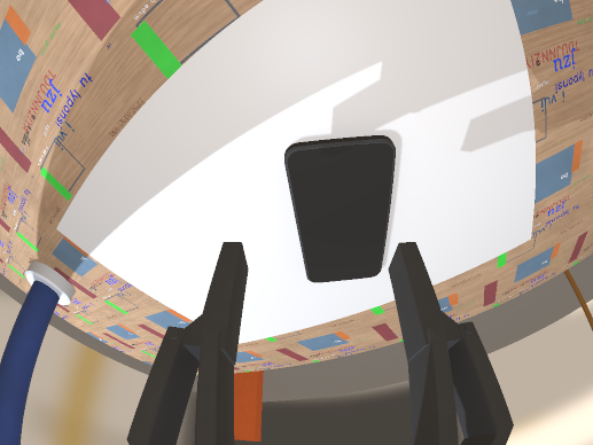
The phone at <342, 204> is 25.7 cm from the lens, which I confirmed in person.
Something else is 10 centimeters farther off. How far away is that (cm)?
35.7 centimeters

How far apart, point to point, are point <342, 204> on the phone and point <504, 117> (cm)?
approximately 18.2 centimeters

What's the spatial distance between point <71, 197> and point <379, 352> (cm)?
approximately 374.9 centimeters

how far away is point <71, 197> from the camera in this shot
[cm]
approximately 26.4 centimeters

